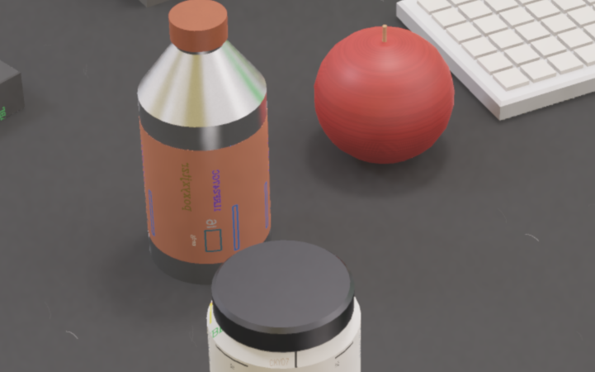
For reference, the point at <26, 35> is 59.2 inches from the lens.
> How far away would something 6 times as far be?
355.2 inches
